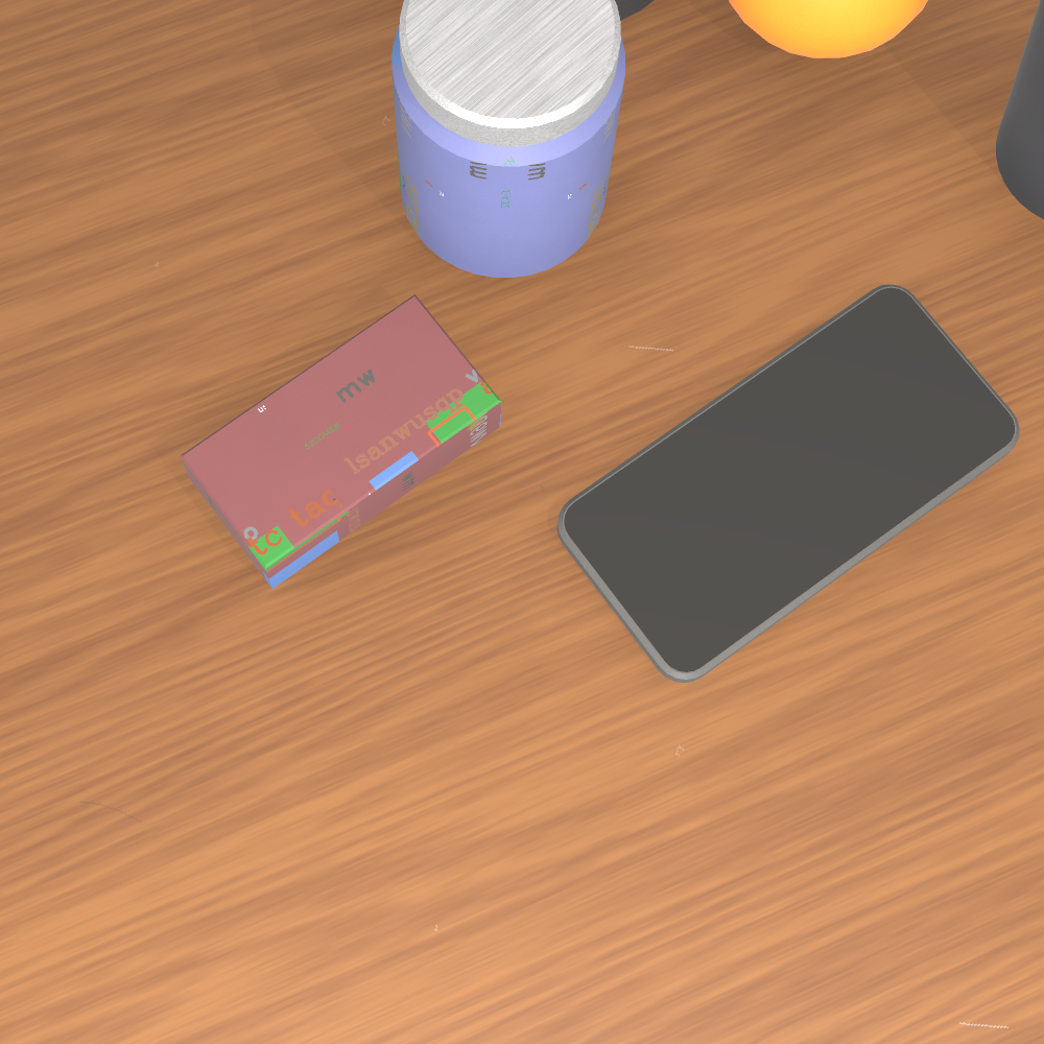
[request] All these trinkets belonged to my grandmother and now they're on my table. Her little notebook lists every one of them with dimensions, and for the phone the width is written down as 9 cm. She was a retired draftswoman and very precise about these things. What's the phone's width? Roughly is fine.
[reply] 9 cm
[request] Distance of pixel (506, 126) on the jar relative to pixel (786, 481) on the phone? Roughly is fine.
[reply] 19 cm
